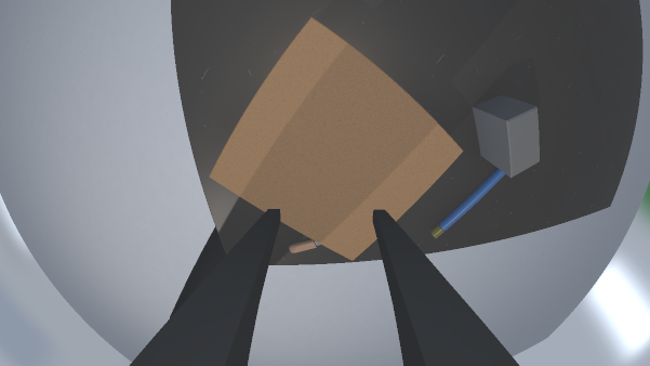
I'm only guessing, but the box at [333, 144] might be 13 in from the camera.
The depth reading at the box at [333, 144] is 7.5 in.
